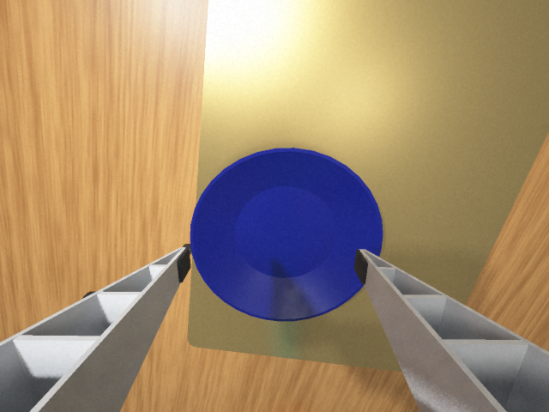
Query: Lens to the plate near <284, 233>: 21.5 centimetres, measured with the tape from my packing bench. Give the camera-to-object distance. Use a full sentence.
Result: The camera sees the plate near <284, 233> at a depth of 21.5 centimetres.
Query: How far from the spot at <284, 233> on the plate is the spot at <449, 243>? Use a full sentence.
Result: The 3D distance between the spot at <284, 233> on the plate and the spot at <449, 243> comes to 13.5 centimetres.
